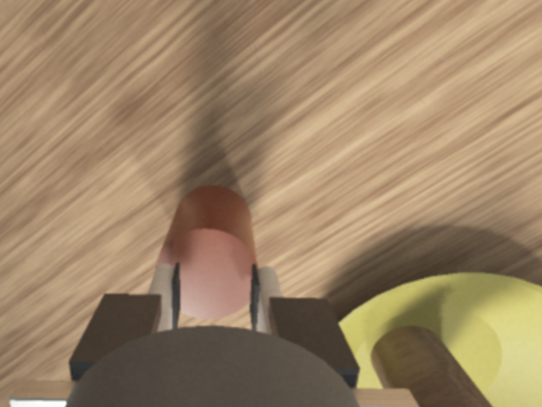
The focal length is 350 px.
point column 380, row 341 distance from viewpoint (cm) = 24.8
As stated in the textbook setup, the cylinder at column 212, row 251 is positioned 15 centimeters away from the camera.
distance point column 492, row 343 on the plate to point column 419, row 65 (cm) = 18.5
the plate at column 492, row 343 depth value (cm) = 25.7
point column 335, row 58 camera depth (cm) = 18.4
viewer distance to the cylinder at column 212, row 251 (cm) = 15
